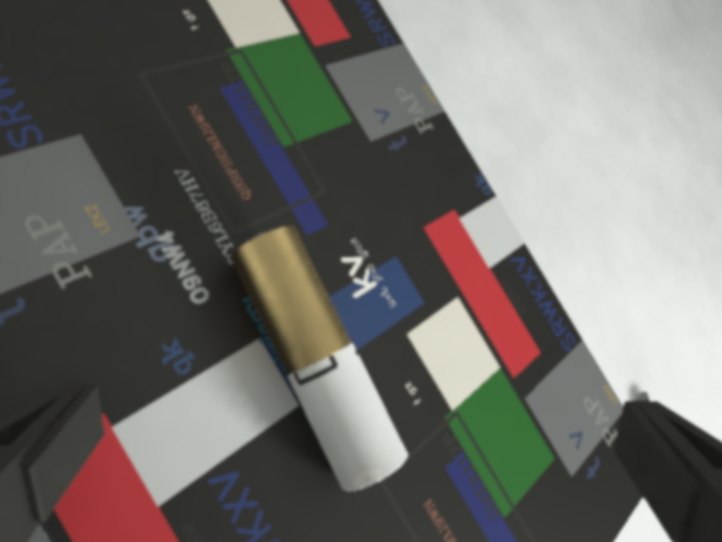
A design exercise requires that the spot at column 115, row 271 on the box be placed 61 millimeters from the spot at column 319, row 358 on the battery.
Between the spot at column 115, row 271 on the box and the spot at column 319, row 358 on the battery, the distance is 53 millimeters.
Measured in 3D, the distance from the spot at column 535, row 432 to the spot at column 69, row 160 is 158 millimeters.
